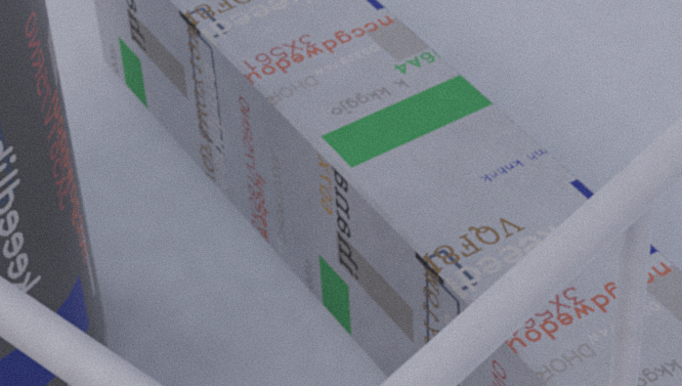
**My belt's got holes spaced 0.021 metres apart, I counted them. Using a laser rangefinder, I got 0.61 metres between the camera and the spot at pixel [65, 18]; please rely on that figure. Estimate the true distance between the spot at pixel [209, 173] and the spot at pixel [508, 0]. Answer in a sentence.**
The straight-line distance between the spot at pixel [209, 173] and the spot at pixel [508, 0] is 0.124 metres.

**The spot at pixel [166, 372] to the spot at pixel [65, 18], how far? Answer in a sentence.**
The straight-line distance between the spot at pixel [166, 372] and the spot at pixel [65, 18] is 0.162 metres.

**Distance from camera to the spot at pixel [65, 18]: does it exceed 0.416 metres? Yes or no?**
yes

